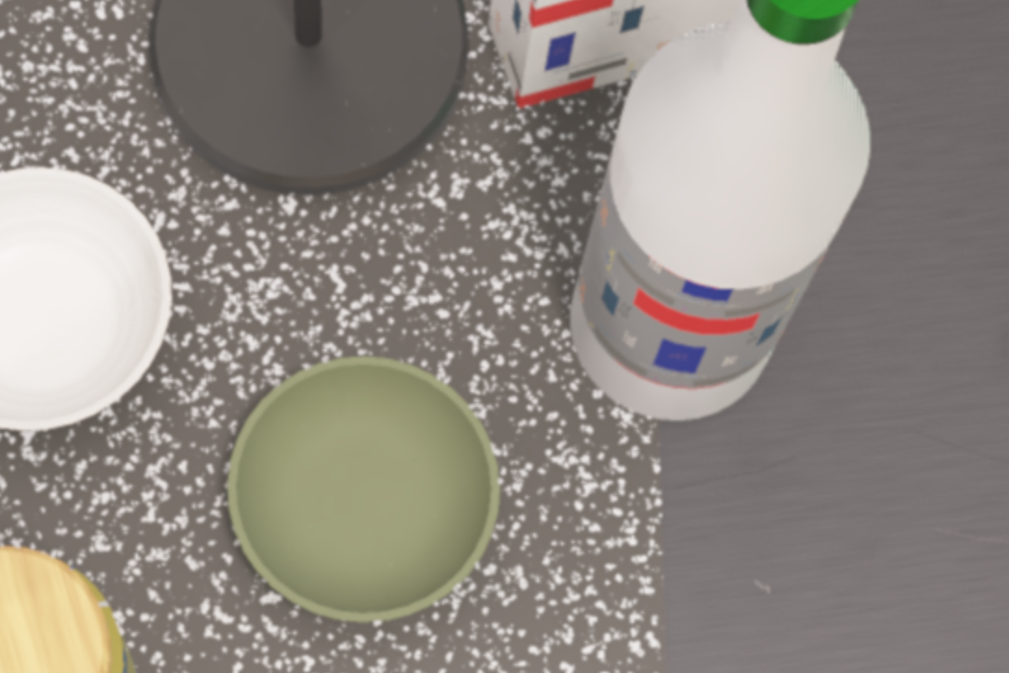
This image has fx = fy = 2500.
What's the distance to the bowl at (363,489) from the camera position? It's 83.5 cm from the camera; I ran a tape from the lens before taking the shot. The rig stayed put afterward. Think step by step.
Distance from the camera ≈ 83.5 cm, as given
So the depth is 83.5 cm.
